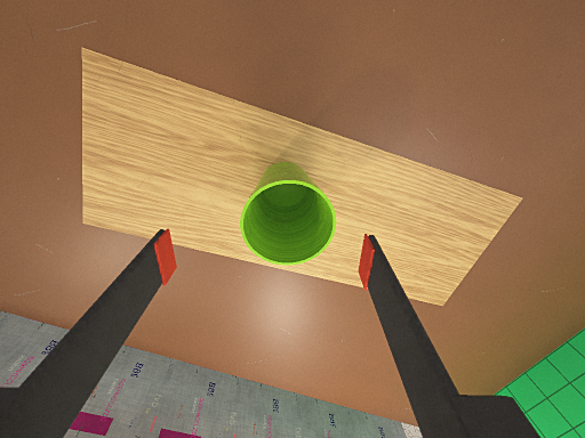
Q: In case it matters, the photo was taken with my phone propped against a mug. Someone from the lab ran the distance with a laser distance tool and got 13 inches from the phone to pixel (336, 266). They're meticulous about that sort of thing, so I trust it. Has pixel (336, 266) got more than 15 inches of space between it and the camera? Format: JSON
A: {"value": false}
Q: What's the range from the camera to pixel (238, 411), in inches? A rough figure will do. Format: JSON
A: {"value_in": 18}
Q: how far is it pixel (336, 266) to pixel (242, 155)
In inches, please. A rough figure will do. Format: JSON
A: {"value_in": 7}
